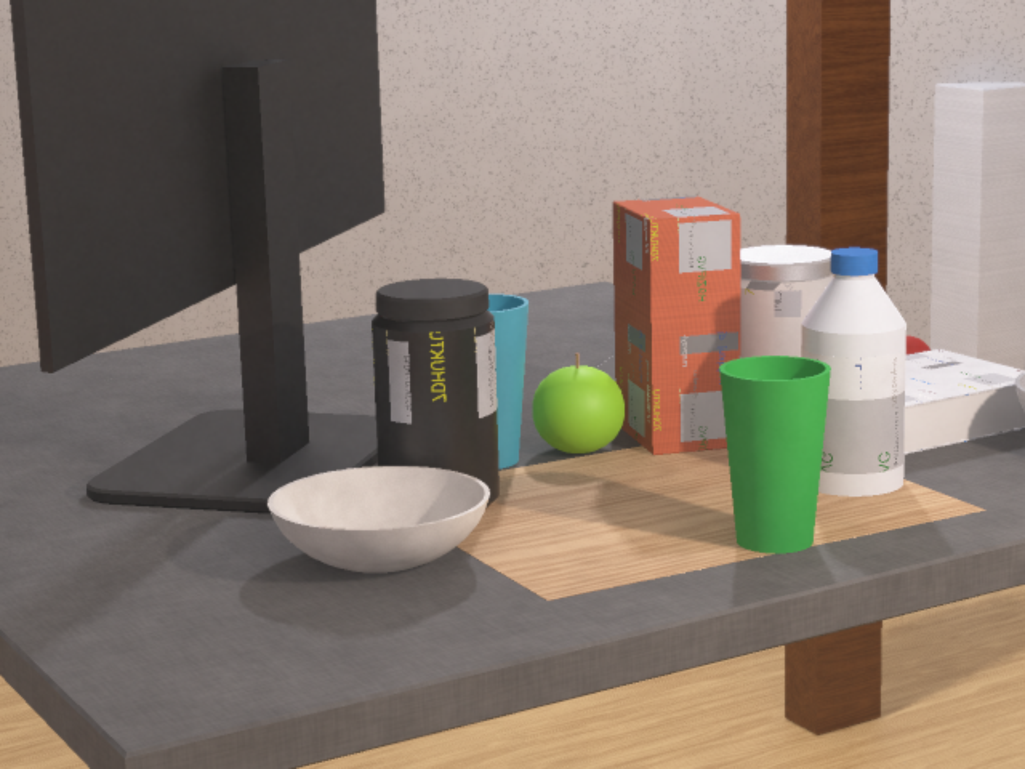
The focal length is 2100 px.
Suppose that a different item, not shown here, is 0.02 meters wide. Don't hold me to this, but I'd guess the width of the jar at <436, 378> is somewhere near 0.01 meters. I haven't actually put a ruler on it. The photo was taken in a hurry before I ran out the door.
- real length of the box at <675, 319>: 0.18 meters
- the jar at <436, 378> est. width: 0.08 meters
